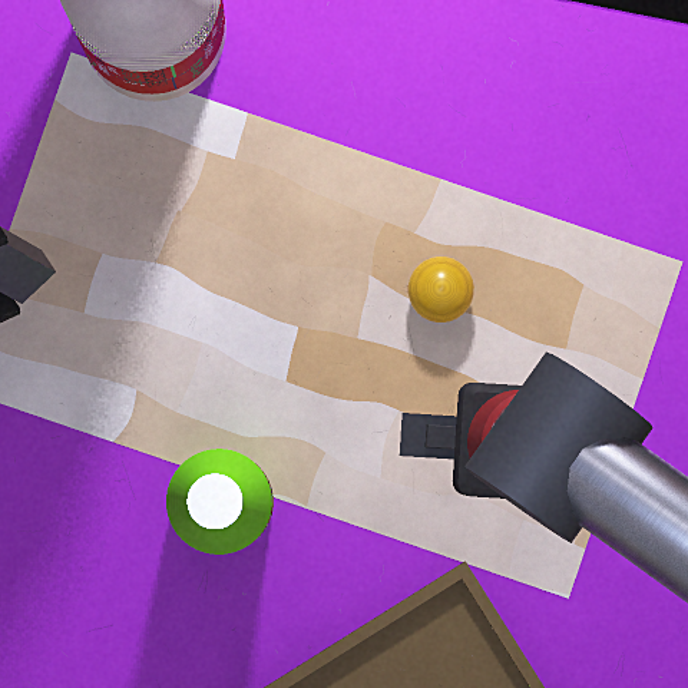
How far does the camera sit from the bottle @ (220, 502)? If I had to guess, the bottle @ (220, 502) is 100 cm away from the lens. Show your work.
Real span ≈ 6.0 cm
Endpoints: (166, 501), (273, 501)
Span in the image = 273 - 166 = 107 px
Focal length ≈ 3730 px
Depth = focal length · real span / span in the image = 3730 · 6.0 / 107 = 209.2 cm
